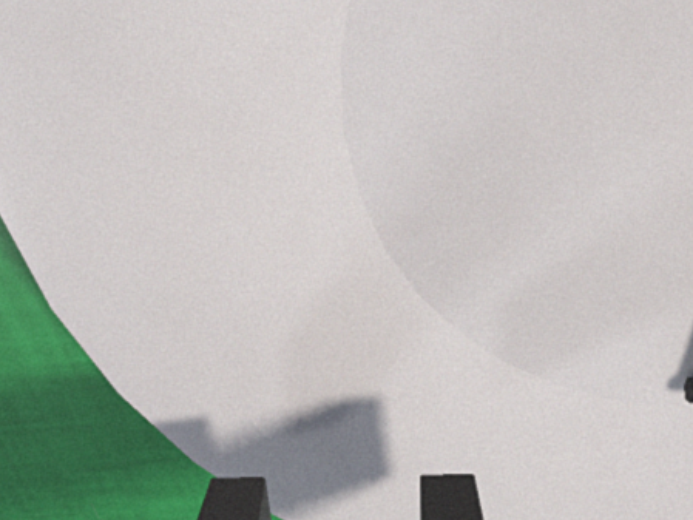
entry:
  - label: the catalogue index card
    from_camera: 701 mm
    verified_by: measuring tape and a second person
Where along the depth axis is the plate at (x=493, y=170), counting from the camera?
about 132 mm
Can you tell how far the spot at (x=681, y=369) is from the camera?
about 156 mm
